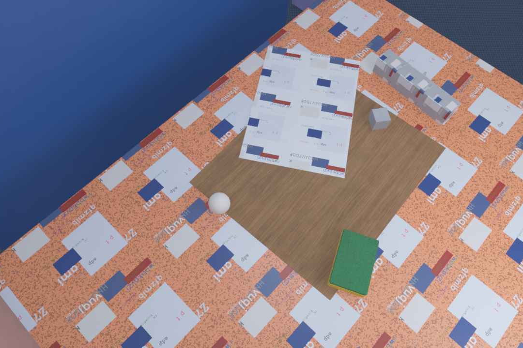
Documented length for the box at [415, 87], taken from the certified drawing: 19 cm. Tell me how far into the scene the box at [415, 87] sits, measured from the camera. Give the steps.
Actual size = 19.0 cm (as stated)
Edges: (378, 57), (451, 114)
Size in pixels = sqrt((451 - 378)**2 + (114 - 57)**2) = 93 px
Focal length ~ 410 px
Depth = focal length * actual size / size in pixels = 410 * 19.0 / 93 = 83.8 cm
